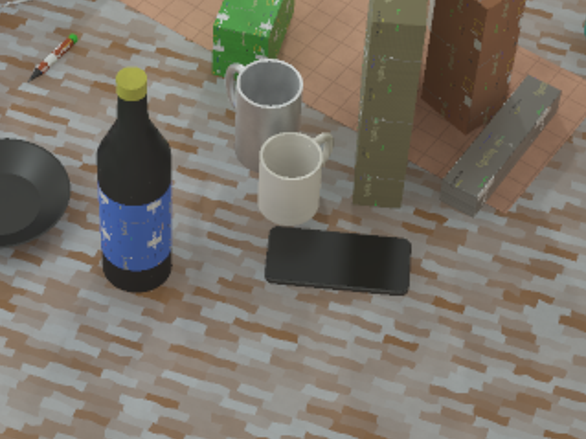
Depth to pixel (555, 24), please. 2.31 m
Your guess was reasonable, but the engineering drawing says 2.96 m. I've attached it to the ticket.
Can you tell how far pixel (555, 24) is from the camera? 2.96 m
